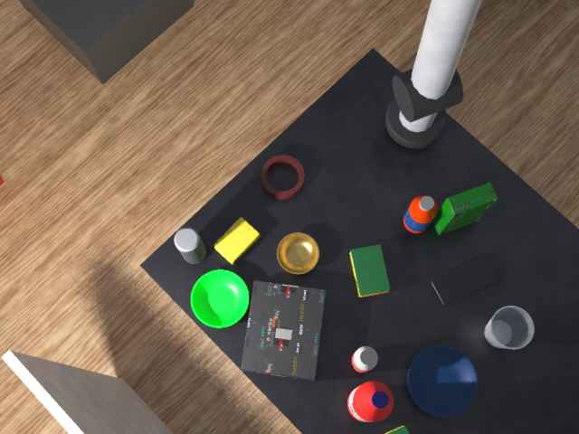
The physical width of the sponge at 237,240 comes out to 6 centimetres.
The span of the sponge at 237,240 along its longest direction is 9 centimetres.
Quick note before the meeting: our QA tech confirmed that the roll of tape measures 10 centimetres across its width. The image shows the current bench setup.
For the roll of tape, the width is 10 centimetres.
